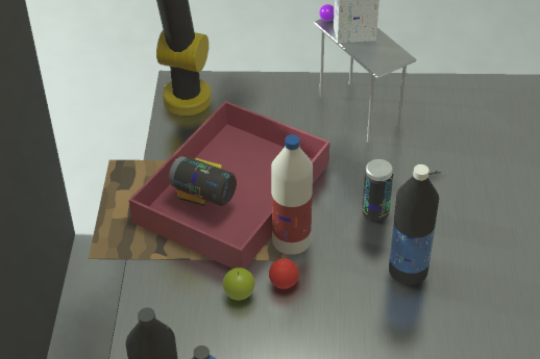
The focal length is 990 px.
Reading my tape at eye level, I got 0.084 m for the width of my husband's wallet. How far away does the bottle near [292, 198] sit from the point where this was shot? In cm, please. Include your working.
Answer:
True size: about 8.2 cm
Endpoints: (272, 194), (311, 194)
Apparent size = 311 - 272 = 39 px
Distance from the camera = focal length * true size / apparent size = 990 * 8.2 / 39 = 208.2 cm
